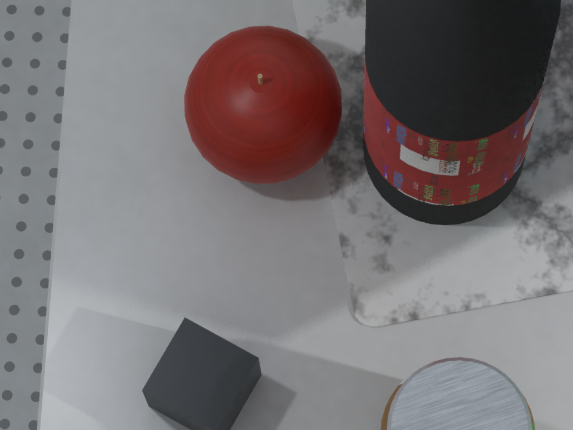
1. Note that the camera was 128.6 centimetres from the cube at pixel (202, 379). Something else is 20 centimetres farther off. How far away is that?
148.6 centimetres
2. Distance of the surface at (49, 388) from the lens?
133.2 centimetres
